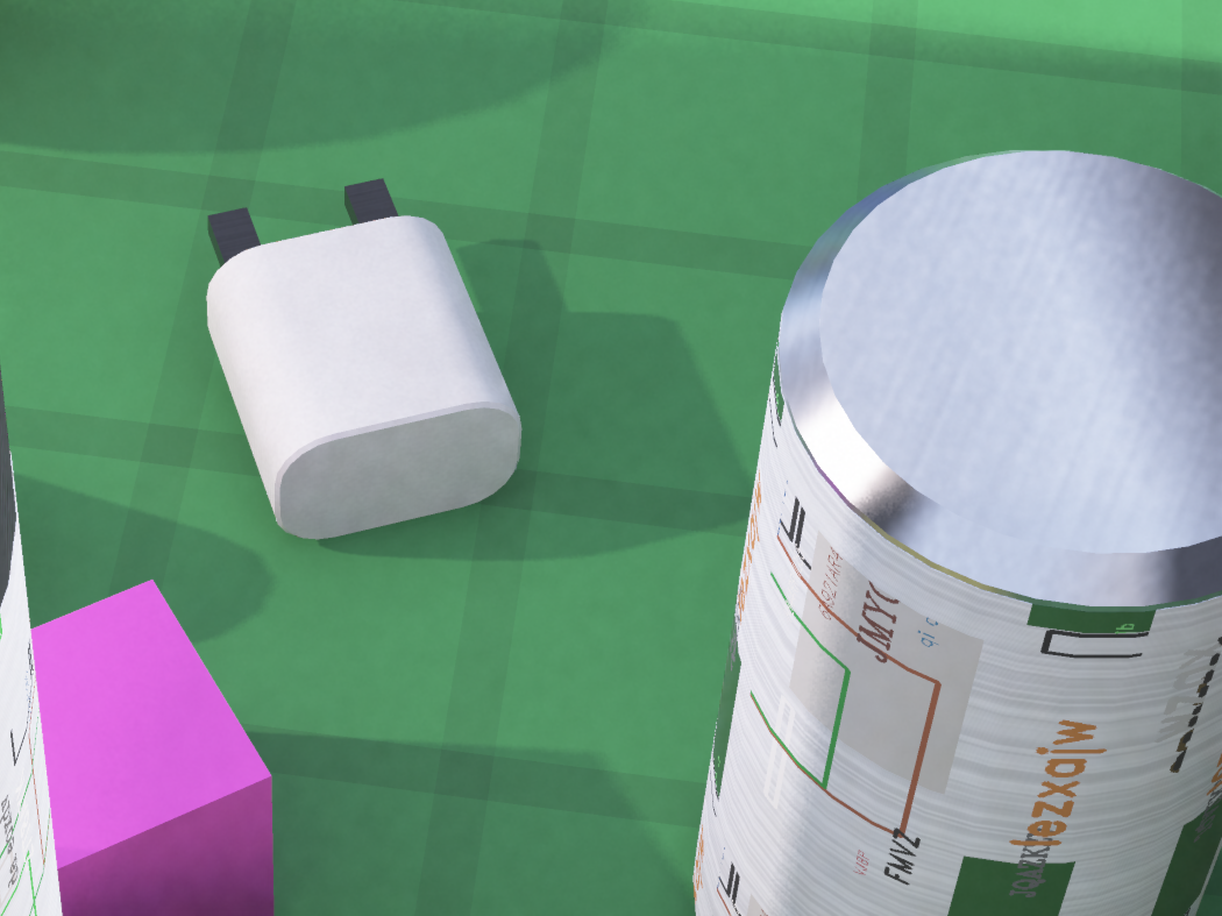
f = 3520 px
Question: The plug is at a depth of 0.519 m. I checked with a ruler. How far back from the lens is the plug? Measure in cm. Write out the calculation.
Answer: Depth ≈ 51.9 cm (as stated)
No estimate is needed, so the answer is 51.9 cm.
